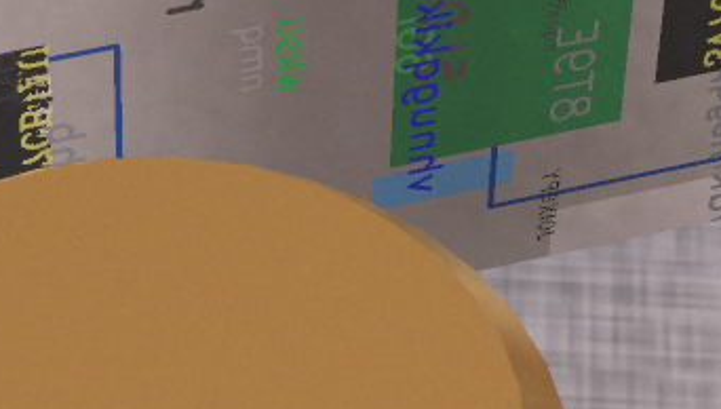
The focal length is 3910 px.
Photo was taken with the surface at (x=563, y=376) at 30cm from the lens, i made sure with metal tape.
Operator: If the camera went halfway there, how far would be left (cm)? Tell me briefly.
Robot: That comes to 15cm.
